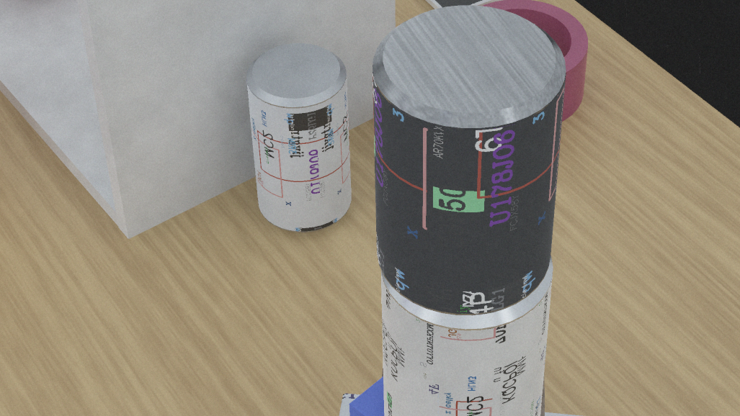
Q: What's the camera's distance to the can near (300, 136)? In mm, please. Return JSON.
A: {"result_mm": 992}
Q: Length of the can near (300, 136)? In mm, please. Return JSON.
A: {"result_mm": 133}
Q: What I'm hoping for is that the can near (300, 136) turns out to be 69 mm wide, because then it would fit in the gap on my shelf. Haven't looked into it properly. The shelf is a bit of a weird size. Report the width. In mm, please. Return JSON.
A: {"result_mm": 64}
